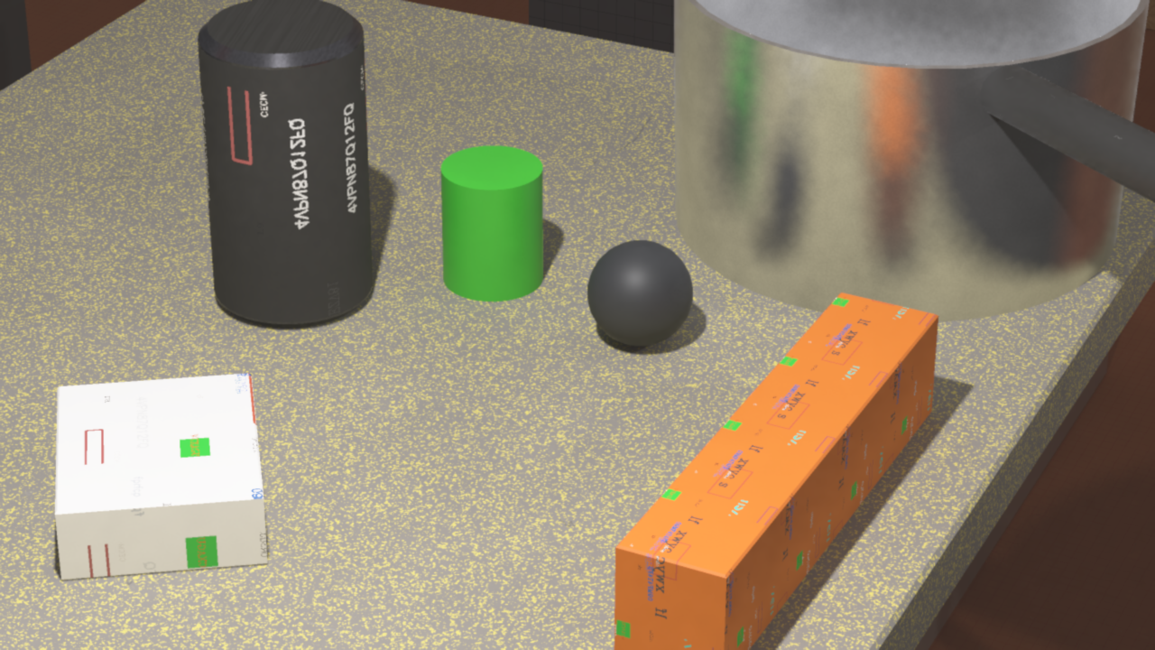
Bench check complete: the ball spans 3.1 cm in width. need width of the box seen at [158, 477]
5.3 cm.

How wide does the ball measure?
3.1 cm.

